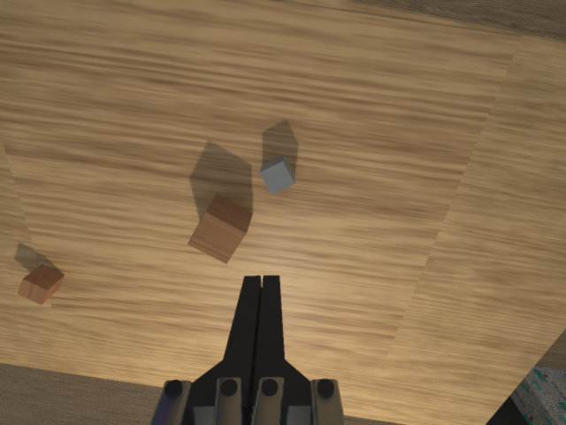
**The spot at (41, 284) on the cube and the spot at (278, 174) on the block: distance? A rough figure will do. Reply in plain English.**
The distance from the spot at (41, 284) on the cube to the spot at (278, 174) on the block is 31 cm.

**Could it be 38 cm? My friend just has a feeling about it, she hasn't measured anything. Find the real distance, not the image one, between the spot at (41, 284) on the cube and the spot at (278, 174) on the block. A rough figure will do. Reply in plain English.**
A straight line from the spot at (41, 284) on the cube to the spot at (278, 174) on the block would be 31 cm long.

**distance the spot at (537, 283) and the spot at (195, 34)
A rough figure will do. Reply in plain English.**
Straight-line distance, the spot at (537, 283) to the spot at (195, 34): 44 cm.

